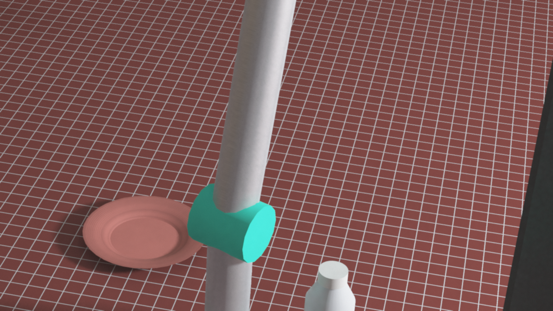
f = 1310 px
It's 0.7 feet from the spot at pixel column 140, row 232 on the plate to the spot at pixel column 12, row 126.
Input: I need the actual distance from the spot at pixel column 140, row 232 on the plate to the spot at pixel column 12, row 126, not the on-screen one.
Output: No need to estimate: it's 0.7 feet.
